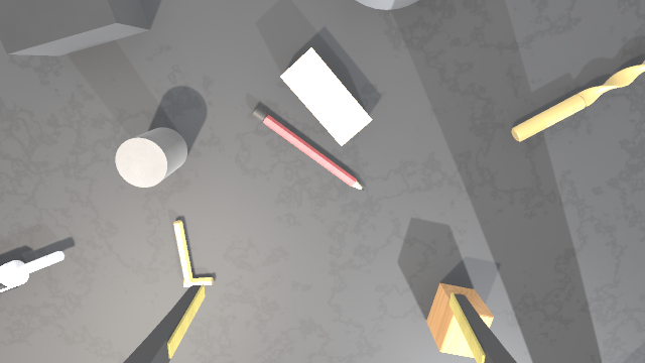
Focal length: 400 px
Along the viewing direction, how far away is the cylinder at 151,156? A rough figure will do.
The scene depth at the cylinder at 151,156 is 26 cm.

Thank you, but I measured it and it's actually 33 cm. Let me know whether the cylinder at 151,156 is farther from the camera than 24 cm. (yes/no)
Yes.

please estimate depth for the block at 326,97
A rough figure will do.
The scene depth at the block at 326,97 is 35 cm.

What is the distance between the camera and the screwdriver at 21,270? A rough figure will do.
Measured from the camera, the screwdriver at 21,270 is 40 cm away.

